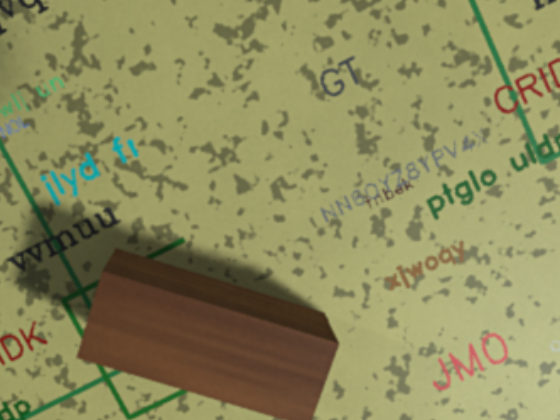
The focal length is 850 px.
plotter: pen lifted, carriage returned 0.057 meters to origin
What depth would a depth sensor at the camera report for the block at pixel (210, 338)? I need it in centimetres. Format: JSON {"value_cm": 23}
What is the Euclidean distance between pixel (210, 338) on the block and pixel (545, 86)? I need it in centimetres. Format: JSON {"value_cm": 12.5}
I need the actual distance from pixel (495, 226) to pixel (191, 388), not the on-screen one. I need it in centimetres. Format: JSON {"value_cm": 10.6}
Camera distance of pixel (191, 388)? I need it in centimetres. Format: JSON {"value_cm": 23.2}
